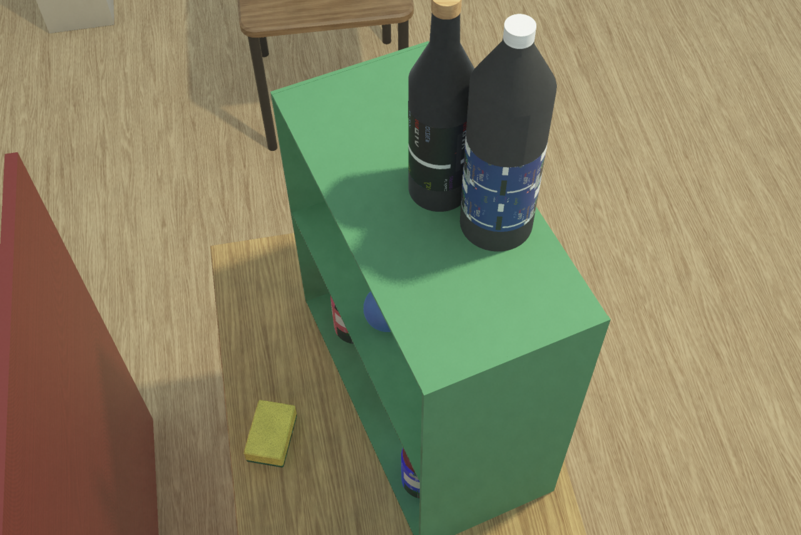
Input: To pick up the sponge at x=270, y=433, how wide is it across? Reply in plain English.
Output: 6.7cm or so.
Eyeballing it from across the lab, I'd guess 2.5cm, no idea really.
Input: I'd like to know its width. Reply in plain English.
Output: Approximately 6.7cm.
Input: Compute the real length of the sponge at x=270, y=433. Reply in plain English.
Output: close to 10.1cm
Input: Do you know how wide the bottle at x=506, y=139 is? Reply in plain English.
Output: I'd say 8.6cm.
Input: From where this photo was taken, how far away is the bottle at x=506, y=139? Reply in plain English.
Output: The bottle at x=506, y=139 sits about 99.6cm away.
